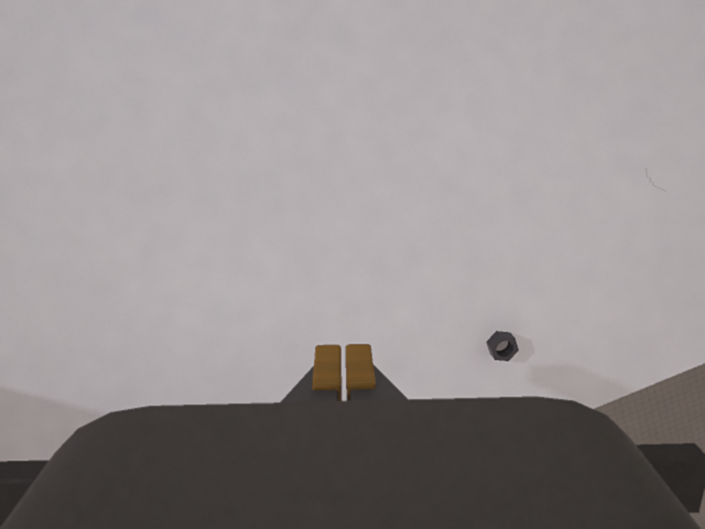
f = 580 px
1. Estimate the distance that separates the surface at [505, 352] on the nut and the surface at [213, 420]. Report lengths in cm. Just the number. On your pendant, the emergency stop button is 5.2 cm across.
14.7
